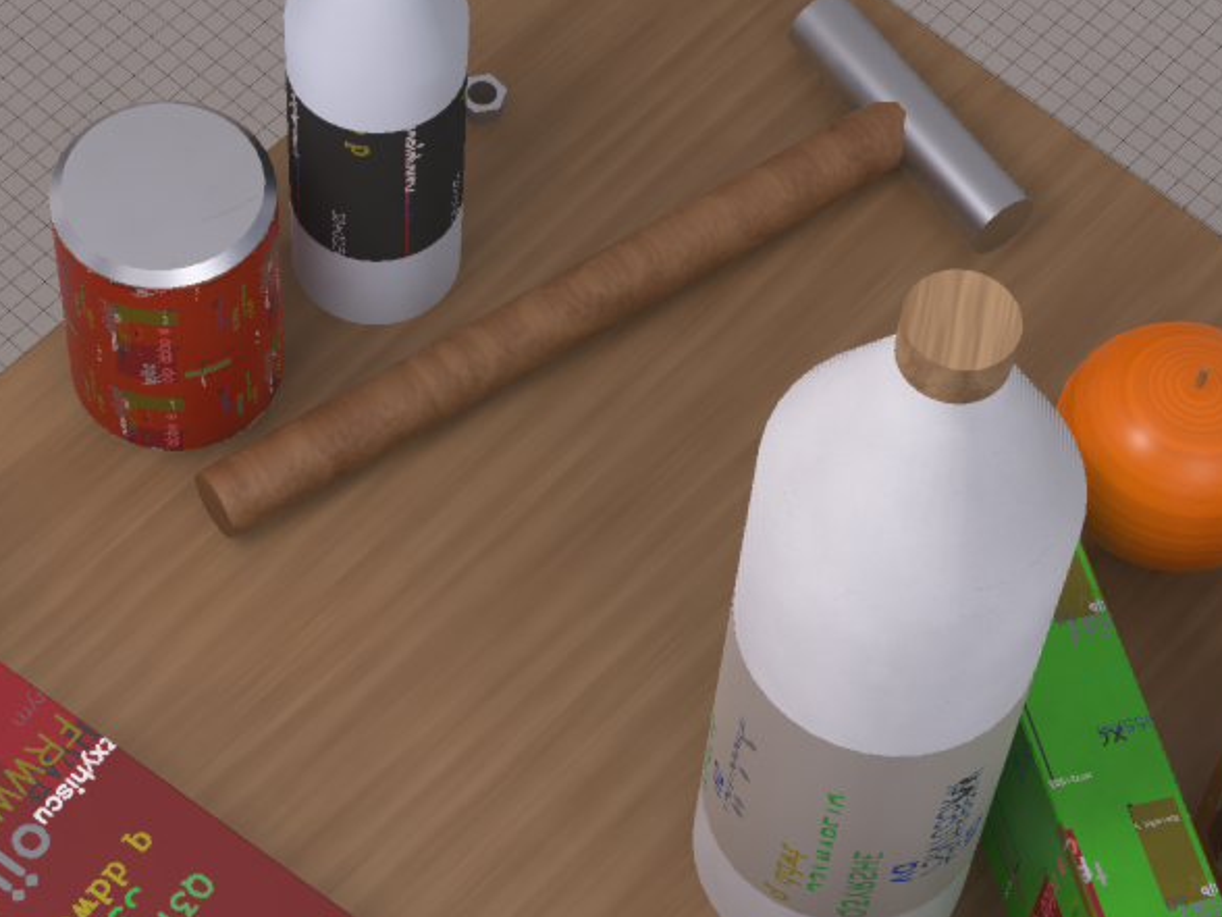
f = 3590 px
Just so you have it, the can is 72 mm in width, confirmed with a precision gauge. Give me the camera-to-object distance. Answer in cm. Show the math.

Physical size ≈ 7.2 cm (from the question)
Edge pixels: (58, 280), (280, 271)
Size in pixels = √((280 - 58)² + (280 - 271)²) = 222 px
Depth = focal length × physical size / size in pixels = 3590 × 7.2 / 222 = 116.4 cm
